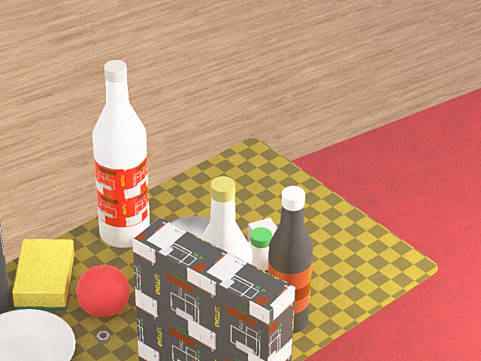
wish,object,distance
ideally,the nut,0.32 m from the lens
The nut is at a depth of 1.79 m.
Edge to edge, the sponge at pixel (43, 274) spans 0.08 m.
